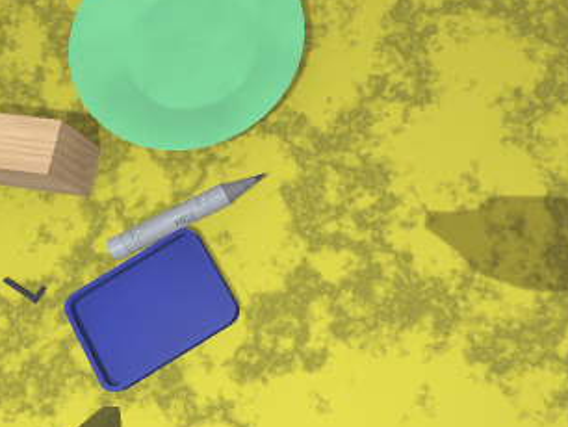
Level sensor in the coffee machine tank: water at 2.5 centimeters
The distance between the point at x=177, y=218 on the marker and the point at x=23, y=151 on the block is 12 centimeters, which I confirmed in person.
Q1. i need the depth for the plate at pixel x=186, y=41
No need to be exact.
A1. About 52 centimeters

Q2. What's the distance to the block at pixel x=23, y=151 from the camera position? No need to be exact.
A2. About 45 centimeters

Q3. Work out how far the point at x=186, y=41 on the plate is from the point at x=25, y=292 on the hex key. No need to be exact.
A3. About 25 centimeters

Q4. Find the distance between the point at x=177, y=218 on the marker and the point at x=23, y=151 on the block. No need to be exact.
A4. 12 centimeters

